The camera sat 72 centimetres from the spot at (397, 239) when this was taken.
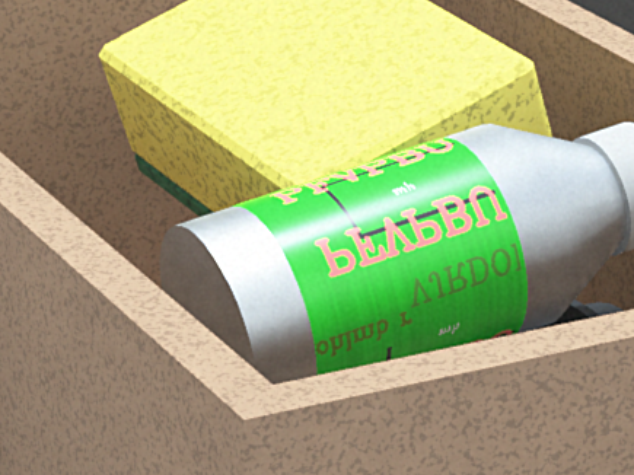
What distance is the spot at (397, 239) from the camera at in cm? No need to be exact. 72 centimetres
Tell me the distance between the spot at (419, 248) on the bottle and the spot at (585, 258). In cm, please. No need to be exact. 5 centimetres
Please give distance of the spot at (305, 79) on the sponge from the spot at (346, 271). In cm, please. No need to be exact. 11 centimetres
